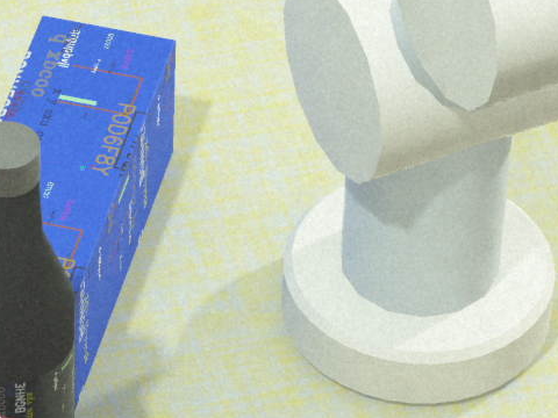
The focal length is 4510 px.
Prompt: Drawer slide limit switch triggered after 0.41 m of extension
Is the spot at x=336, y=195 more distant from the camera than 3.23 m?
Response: No.

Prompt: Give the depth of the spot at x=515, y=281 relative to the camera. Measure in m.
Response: 2.16 m.

